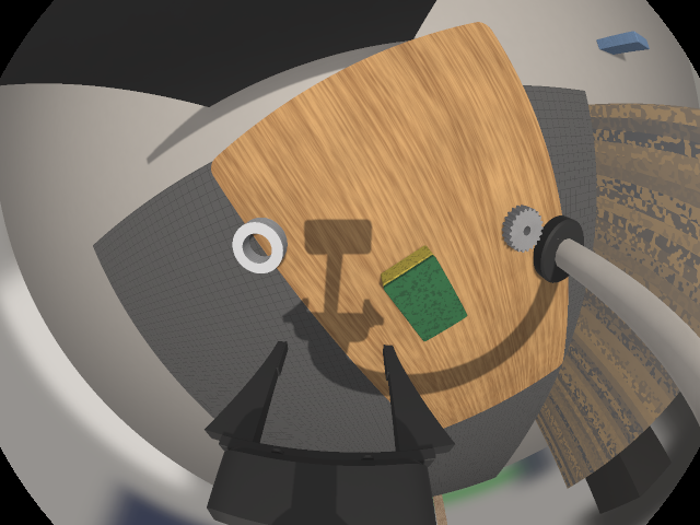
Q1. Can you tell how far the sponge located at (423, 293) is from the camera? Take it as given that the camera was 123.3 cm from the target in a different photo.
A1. 23.7 cm

